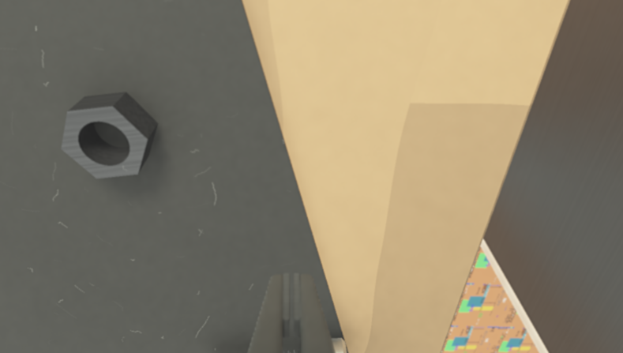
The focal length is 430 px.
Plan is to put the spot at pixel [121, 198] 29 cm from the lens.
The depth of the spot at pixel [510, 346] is 159.2 cm.
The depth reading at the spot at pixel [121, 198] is 17.4 cm.
